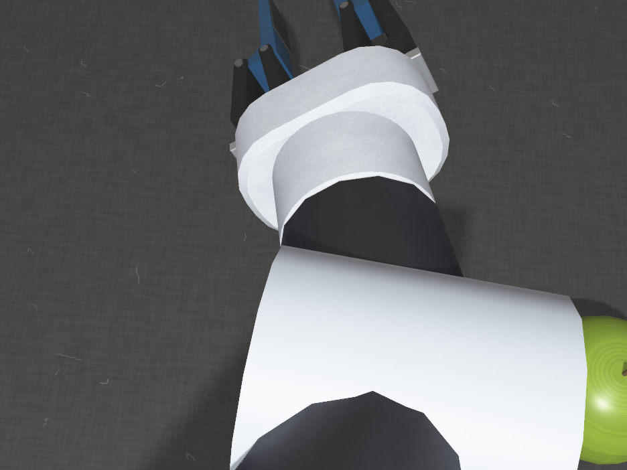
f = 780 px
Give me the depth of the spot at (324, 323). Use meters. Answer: 0.201
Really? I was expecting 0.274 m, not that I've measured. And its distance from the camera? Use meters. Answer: 0.201
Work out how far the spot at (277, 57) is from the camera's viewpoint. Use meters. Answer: 0.391
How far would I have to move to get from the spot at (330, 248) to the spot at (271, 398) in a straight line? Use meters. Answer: 0.063
